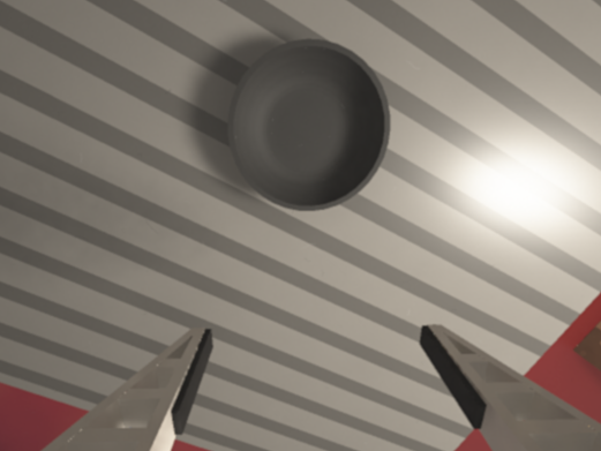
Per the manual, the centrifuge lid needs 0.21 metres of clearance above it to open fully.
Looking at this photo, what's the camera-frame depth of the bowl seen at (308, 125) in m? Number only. 0.17
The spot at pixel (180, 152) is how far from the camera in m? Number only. 0.173
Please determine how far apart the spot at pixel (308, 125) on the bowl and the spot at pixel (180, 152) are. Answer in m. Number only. 0.076
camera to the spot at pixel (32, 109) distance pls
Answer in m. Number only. 0.161
